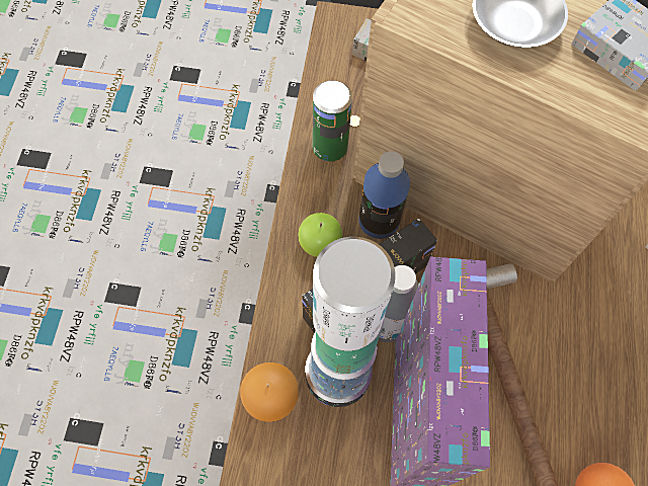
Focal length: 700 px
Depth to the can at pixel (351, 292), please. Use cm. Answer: It's about 55 cm away.
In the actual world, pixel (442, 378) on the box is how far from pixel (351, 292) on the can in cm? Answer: It's about 13.2 cm.
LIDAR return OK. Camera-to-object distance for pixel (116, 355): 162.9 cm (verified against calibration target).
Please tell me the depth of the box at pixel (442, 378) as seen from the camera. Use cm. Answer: 56.8 cm.
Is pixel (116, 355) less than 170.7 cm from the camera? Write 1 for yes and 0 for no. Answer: 1
